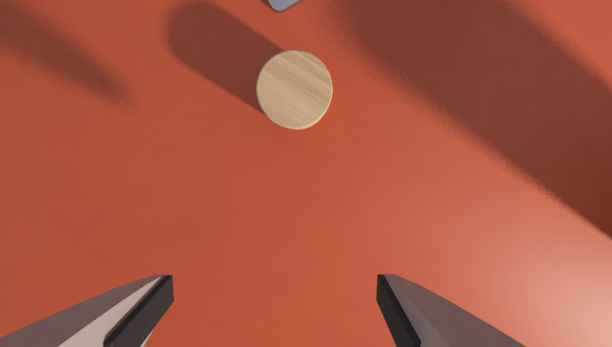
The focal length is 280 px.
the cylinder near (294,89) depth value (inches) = 6
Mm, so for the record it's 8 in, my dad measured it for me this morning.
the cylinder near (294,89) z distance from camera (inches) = 8
